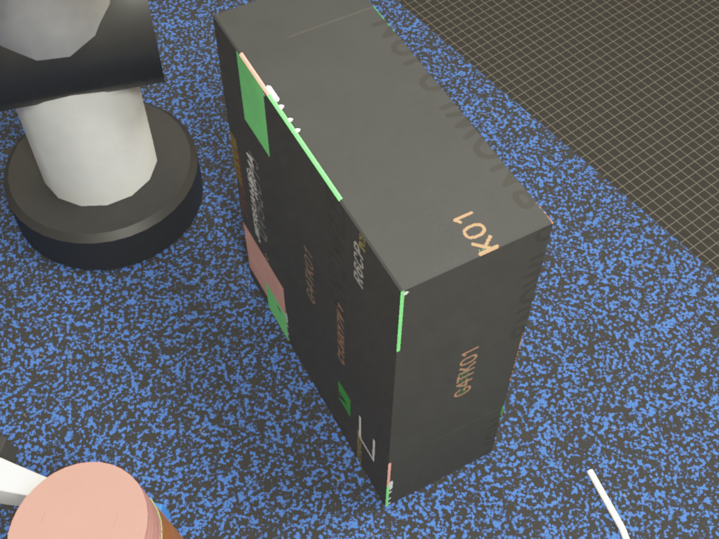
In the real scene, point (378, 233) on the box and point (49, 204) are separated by 0.295 metres, point to point.
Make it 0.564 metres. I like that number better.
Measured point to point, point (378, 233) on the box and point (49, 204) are 0.295 metres apart.
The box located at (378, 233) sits 0.363 metres from the camera.
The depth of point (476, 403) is 0.468 metres.
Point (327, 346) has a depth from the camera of 0.487 metres.
